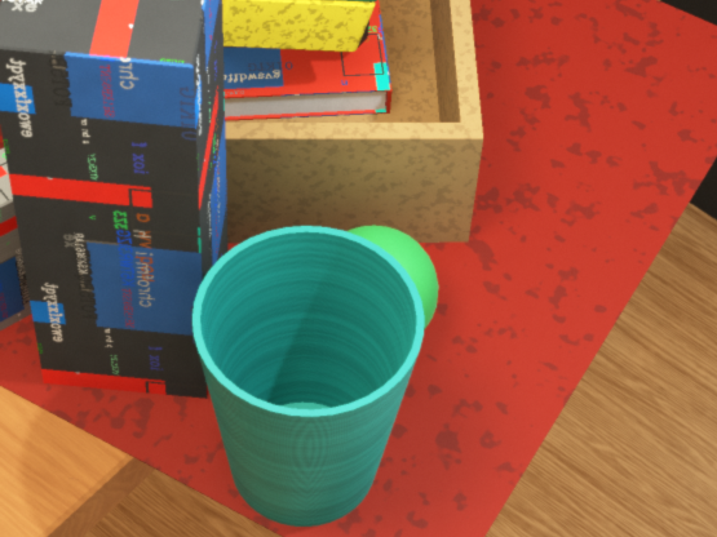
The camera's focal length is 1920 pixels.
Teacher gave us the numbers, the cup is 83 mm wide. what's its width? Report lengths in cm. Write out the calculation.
Real size ≈ 8.3 cm, as given
So the width is 8.3 cm.
